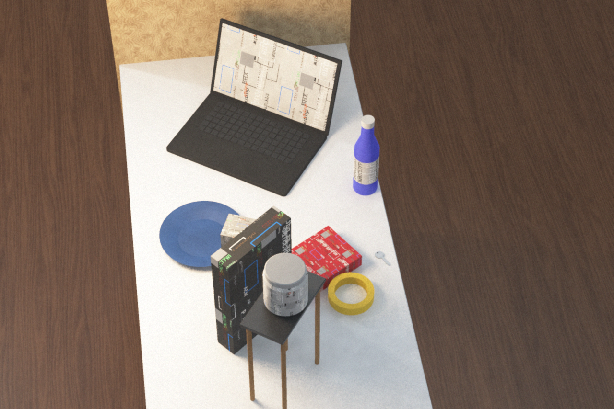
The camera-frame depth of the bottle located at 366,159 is 11 ft.
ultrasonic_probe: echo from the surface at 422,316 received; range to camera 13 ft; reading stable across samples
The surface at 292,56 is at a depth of 11 ft.
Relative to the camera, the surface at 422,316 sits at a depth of 13 ft.
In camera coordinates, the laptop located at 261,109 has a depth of 11 ft.
